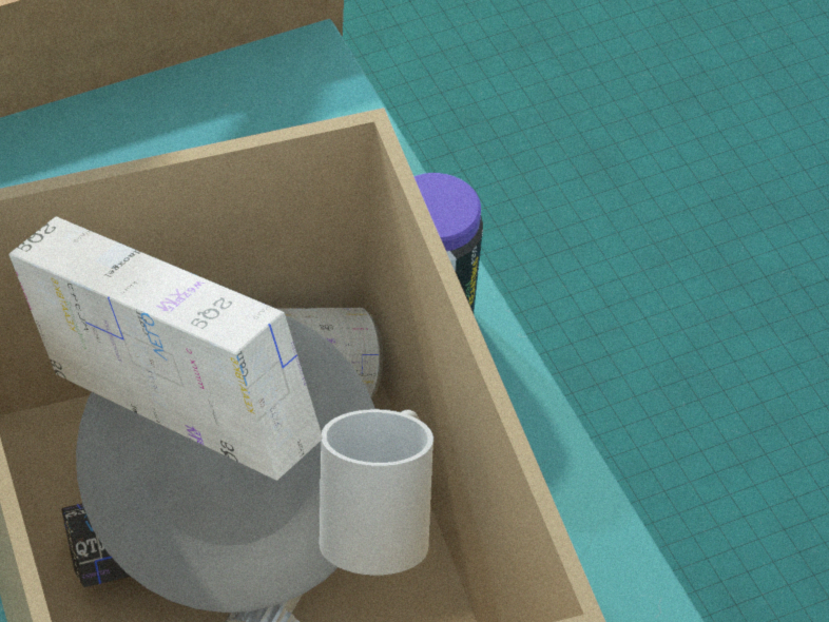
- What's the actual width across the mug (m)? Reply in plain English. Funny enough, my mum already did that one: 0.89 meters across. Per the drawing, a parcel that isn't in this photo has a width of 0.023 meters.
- That 0.89 meters doesn't fit this picture. I'd estimate 0.07 meters.
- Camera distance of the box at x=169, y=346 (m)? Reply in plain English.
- The box at x=169, y=346 sits about 1.45 meters away.
